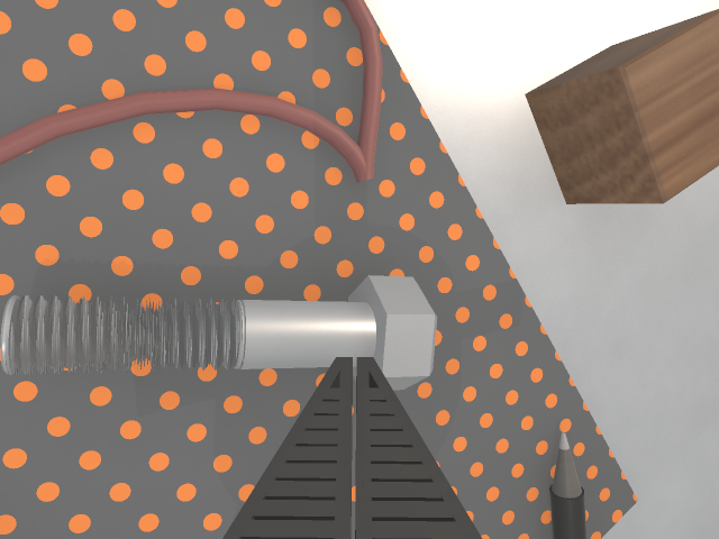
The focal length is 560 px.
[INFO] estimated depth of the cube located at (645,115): 166 mm
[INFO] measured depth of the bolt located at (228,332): 146 mm
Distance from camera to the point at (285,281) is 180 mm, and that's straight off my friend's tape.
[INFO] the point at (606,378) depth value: 238 mm
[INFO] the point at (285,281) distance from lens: 180 mm
